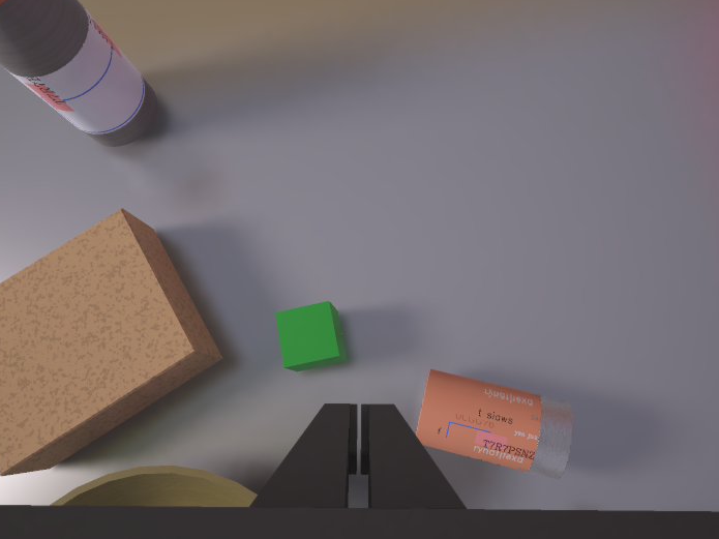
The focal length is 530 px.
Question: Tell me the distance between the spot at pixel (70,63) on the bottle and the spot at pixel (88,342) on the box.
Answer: 13 cm.

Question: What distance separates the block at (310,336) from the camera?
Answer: 24.1 cm.

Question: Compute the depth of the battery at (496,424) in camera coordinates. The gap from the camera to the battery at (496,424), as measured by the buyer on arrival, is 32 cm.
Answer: 32 cm.

